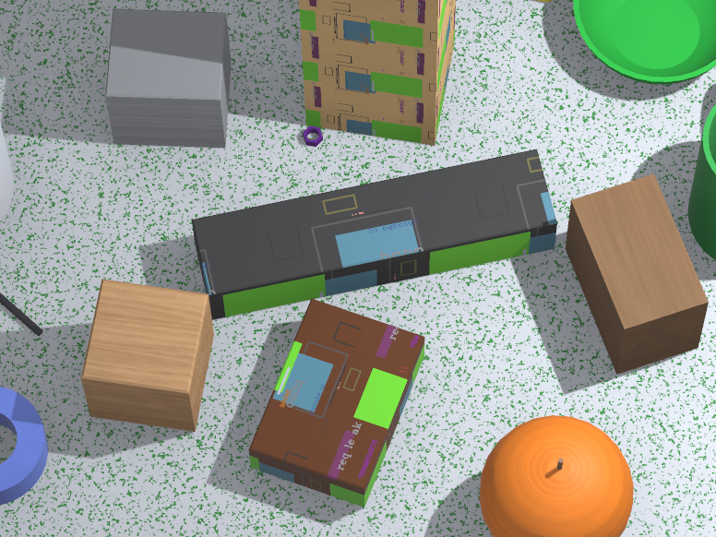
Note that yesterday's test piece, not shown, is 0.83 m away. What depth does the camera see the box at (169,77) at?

around 1.64 m

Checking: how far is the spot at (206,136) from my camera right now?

around 1.68 m

